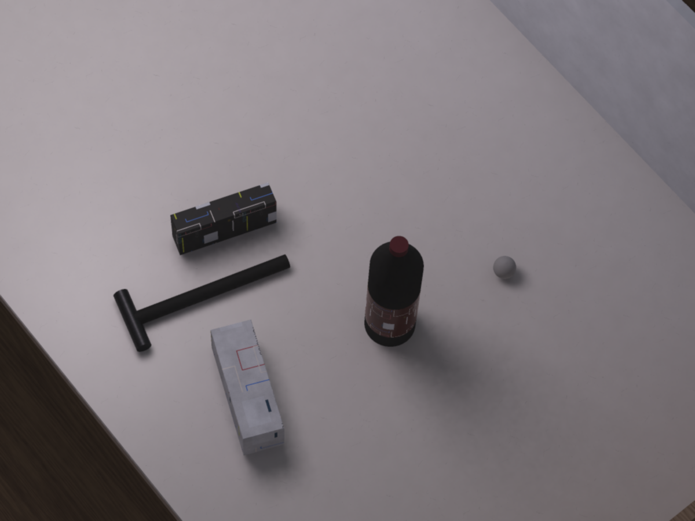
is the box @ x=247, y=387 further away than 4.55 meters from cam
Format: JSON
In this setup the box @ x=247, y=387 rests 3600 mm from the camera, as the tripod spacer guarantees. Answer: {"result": false}
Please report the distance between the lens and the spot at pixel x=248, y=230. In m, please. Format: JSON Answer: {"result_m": 3.8}
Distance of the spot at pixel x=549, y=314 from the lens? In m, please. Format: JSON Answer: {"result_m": 3.76}
